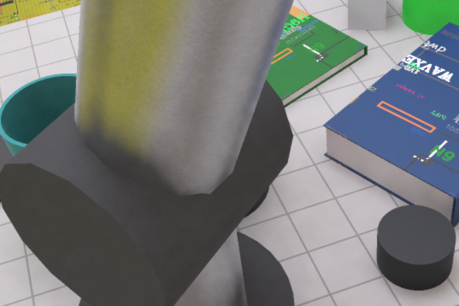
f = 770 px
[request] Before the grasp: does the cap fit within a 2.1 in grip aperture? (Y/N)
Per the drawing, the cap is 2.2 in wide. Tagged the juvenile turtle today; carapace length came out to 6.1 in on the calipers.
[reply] N
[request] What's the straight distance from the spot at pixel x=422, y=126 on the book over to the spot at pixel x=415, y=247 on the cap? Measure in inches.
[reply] 5.1 in
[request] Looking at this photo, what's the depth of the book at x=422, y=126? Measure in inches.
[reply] 26.2 in
